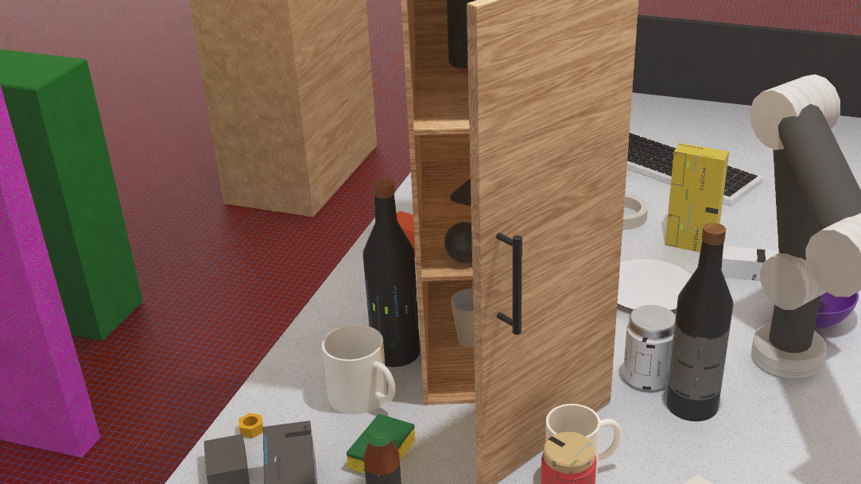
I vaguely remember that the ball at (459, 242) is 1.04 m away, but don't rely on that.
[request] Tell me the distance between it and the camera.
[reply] Roughly 1.42 m.
